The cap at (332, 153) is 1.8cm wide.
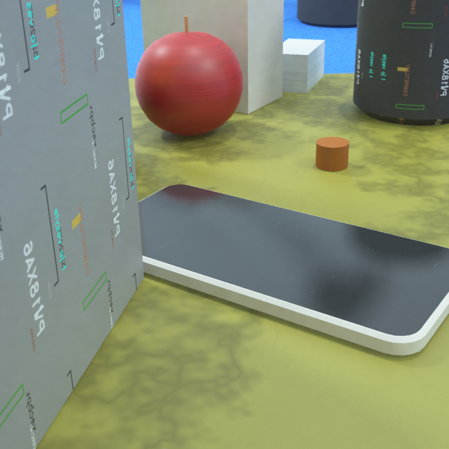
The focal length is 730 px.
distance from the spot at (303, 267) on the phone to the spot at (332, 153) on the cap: 12.7cm
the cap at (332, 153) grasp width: 1.8cm
